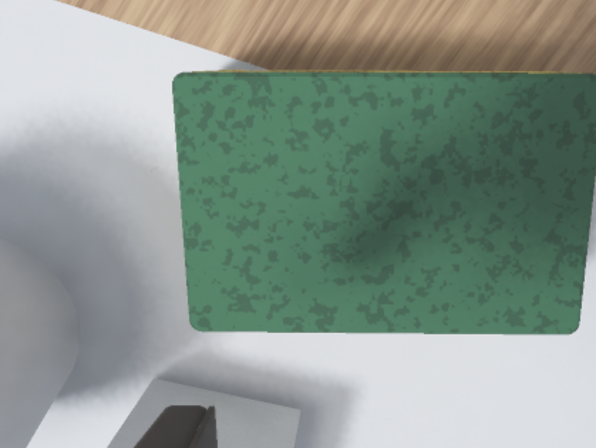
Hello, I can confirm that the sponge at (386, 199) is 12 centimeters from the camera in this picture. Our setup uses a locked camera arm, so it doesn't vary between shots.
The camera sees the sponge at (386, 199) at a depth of 12 centimeters.
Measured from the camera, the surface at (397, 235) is 12.2 centimeters away.
